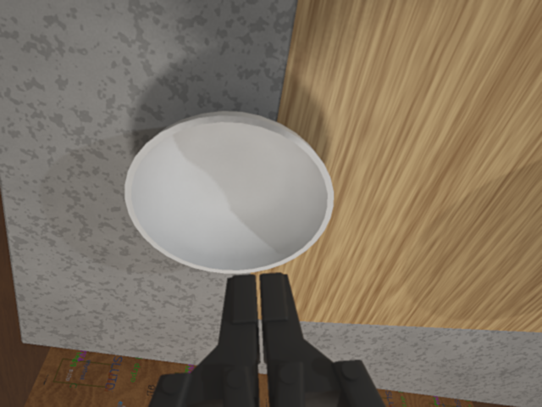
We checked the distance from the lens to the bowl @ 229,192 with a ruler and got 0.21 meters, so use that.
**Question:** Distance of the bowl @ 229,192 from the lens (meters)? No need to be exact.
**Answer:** 0.21 meters, as you mentioned.

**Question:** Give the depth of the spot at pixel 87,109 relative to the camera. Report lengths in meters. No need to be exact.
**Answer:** That's 0.18 meters.

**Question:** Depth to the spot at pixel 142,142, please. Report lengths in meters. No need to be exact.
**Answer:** 0.19 meters.

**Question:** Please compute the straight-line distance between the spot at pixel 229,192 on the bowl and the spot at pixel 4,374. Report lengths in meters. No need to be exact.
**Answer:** I get 2.67 meters.

